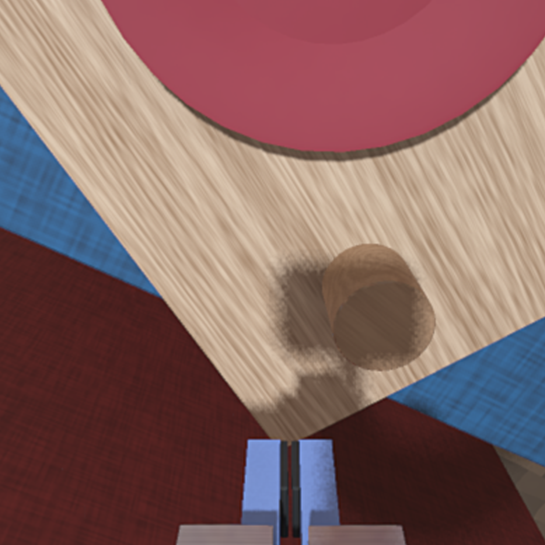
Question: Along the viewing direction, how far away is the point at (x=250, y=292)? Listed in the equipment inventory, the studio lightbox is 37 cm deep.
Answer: 28.6 cm or so.

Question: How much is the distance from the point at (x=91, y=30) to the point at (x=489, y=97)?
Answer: Roughly 17.3 cm.

